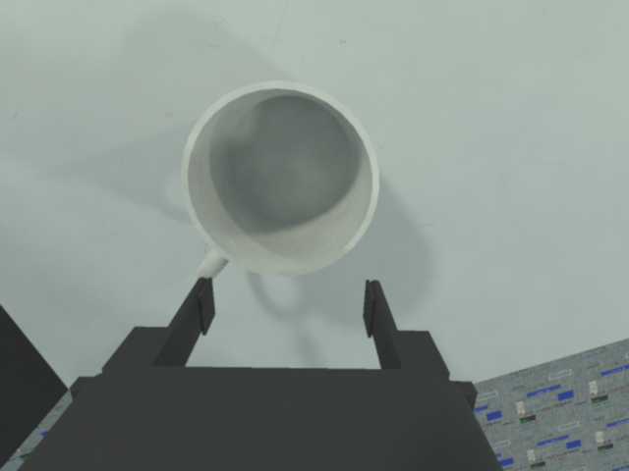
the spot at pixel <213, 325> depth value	28.2 cm
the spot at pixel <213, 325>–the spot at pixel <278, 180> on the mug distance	13.3 cm
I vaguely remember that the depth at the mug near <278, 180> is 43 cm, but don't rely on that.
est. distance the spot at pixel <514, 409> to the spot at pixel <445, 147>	136.9 cm
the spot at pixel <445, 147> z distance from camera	23.6 cm
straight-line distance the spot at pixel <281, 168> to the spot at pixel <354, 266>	9.2 cm
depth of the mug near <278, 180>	23.8 cm
